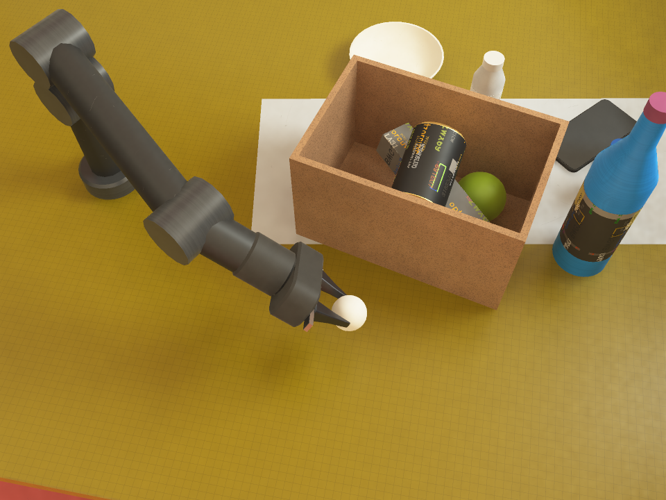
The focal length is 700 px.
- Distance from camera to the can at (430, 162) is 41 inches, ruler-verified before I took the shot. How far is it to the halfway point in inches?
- That would be 20.5 inches.
